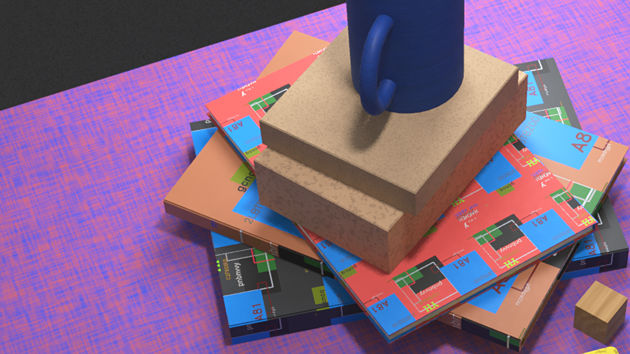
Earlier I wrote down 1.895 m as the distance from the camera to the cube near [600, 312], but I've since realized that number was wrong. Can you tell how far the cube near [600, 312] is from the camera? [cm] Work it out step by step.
True span: about 3.1 cm
Edge pixels: (579, 300), (621, 324)
Span in the image = sqrt((621 - 579)^2 + (324 - 300)^2) = 48 px
Focal length: about 1620 px
Depth = focal length * true span / span in the image = 1620 * 3.1 / 48 = 104.6 cm
